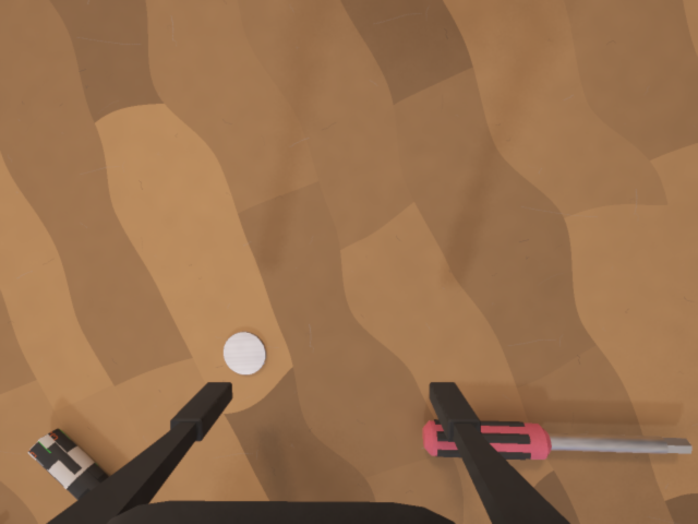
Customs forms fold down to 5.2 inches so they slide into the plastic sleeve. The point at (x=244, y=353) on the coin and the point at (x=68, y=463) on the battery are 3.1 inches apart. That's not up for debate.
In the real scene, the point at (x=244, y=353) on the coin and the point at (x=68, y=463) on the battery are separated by 3.1 inches, point to point.
